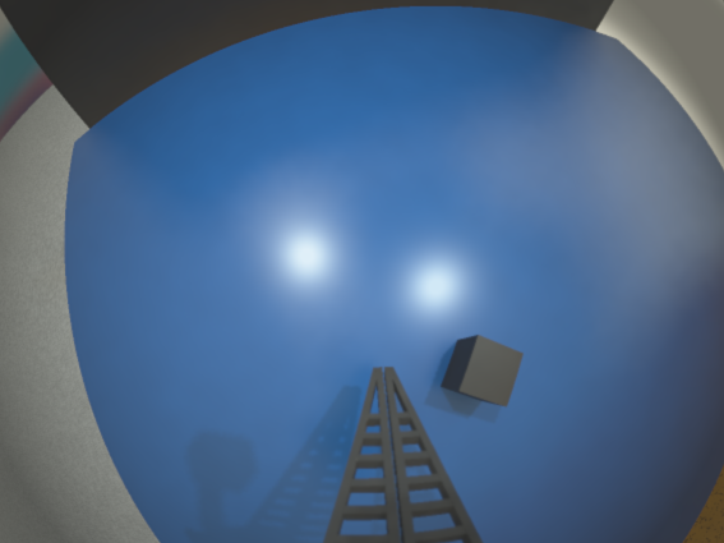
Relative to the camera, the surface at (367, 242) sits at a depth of 174 millimetres.
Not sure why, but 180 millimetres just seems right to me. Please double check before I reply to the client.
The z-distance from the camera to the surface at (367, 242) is 174 millimetres.
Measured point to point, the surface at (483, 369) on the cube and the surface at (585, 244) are 155 millimetres apart.
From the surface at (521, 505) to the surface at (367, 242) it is 207 millimetres.
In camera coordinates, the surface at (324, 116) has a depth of 207 millimetres.
